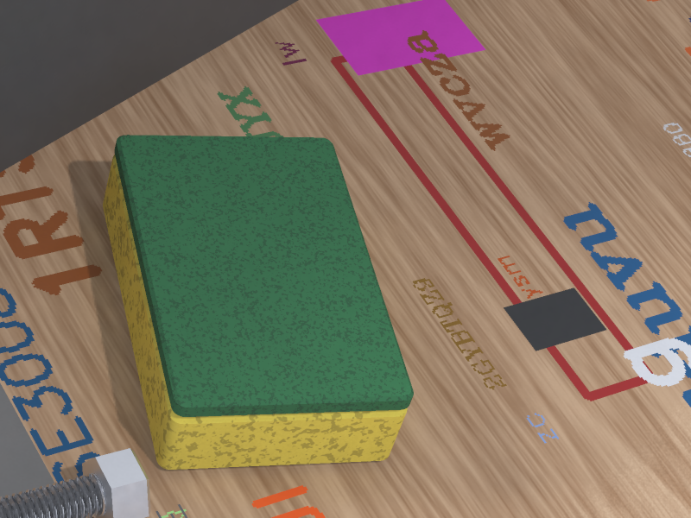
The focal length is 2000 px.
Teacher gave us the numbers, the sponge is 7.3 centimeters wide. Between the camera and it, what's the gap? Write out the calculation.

Actual size ≈ 7.3 cm (from the question)
Edge pixels: (128, 324), (374, 272)
Size in the image = √((374 - 128)² + (324 - 272)²) = 251 px
Depth = focal length · actual size / size in the image = 2000 · 7.3 / 251 = 58.2 cm
